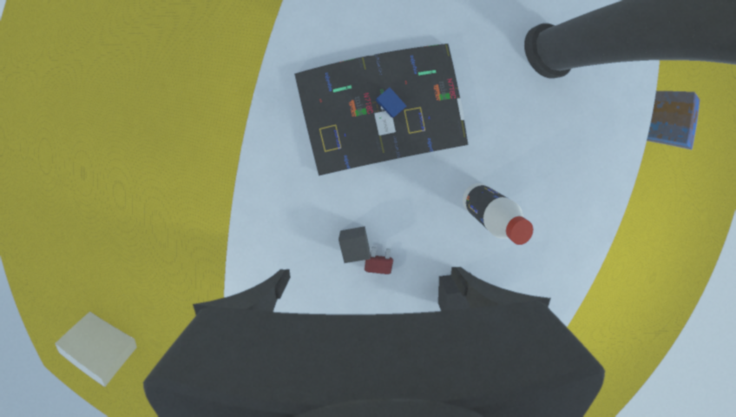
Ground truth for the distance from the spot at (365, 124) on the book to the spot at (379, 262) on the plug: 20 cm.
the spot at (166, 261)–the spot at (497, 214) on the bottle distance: 182 cm
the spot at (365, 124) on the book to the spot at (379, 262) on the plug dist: 20 cm
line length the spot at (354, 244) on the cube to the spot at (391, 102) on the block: 19 cm
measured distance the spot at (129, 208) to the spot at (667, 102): 326 cm
